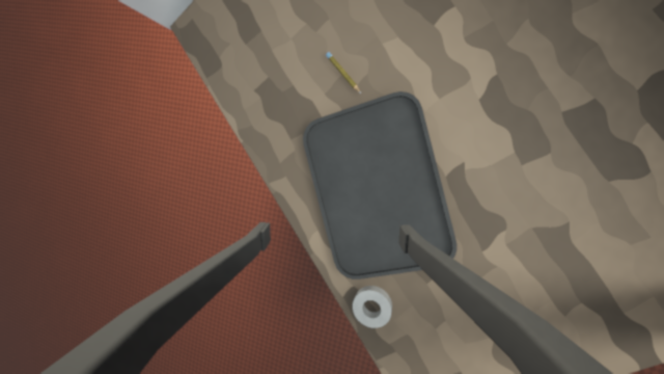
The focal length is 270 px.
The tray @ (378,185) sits 45 cm from the camera.
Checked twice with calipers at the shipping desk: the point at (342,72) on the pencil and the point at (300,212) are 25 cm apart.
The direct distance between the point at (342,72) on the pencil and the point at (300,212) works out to 25 cm.
